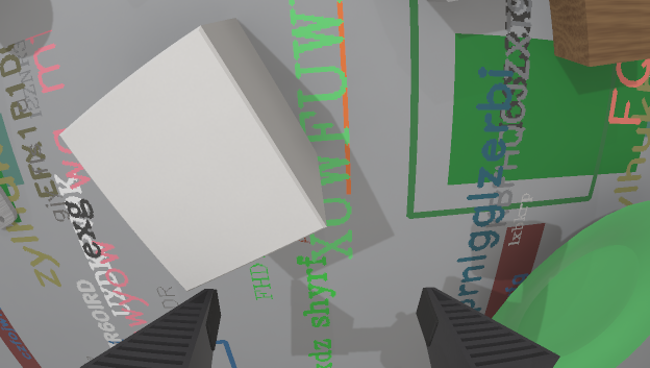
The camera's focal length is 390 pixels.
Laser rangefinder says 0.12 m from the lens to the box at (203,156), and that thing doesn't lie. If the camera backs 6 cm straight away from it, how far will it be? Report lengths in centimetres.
18
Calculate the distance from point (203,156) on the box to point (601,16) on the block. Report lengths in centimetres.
19.1
